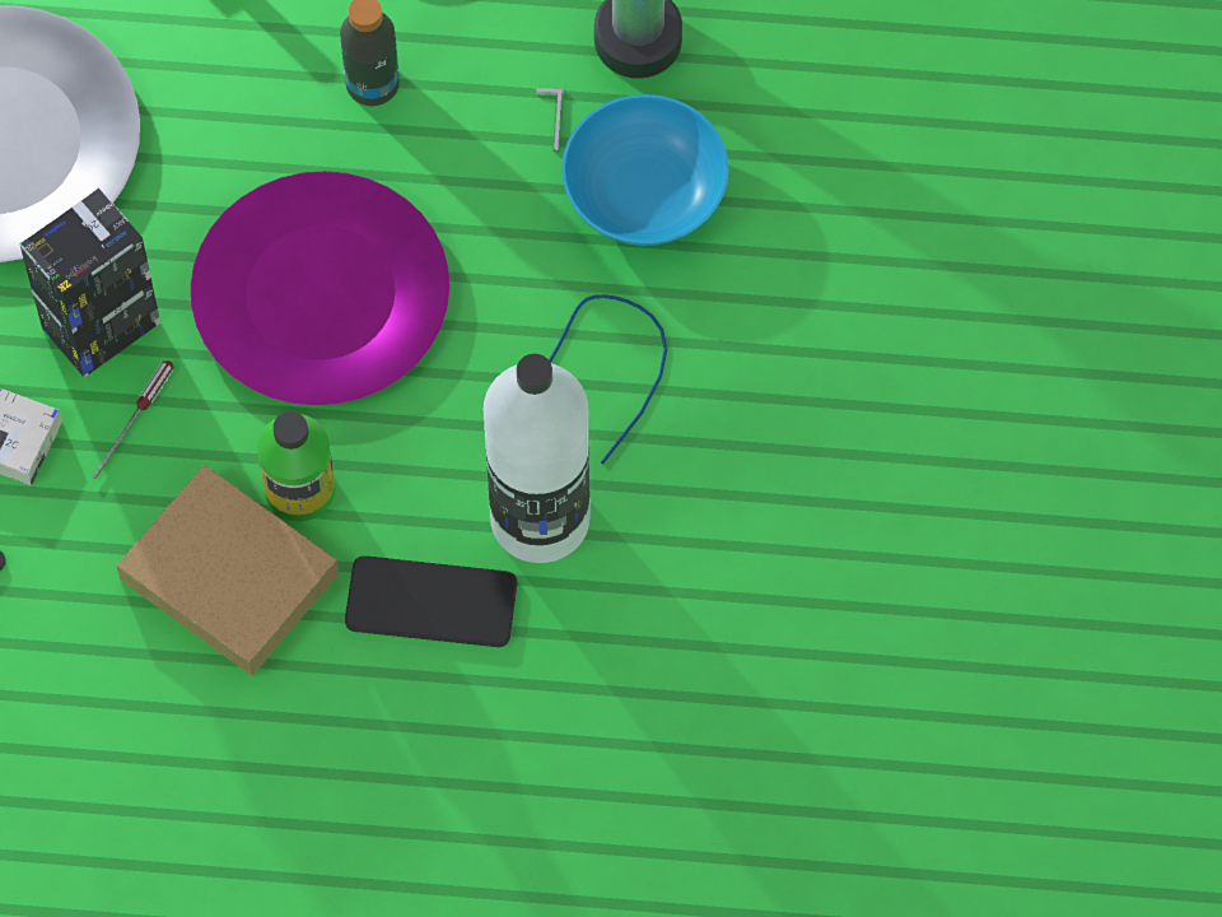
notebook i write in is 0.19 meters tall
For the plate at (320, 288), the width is 0.23 meters.
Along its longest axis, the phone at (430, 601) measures 0.15 meters.
